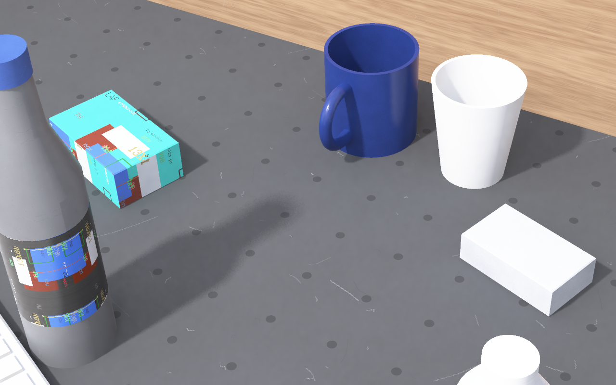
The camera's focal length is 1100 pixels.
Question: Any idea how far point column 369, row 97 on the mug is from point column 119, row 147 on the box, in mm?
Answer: roughly 198 mm

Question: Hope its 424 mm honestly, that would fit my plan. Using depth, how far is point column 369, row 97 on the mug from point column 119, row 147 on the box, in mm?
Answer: Around 198 mm, point to point.

